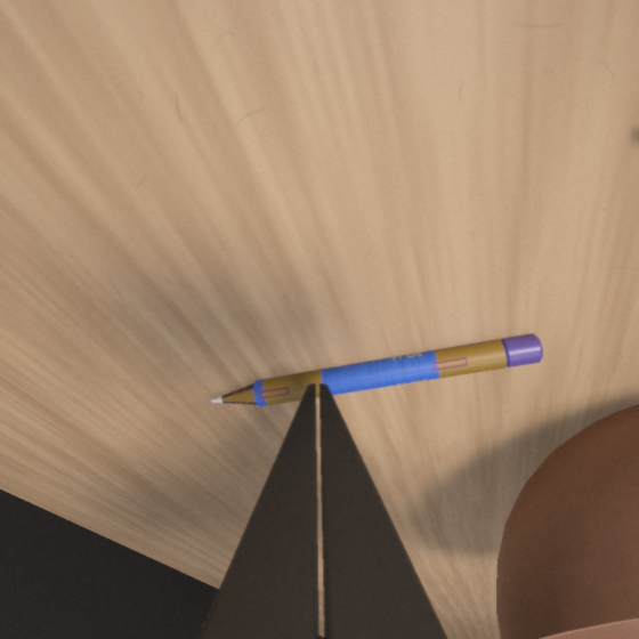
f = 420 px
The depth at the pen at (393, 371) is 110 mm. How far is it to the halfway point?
55 mm
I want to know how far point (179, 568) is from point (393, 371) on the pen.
234 mm
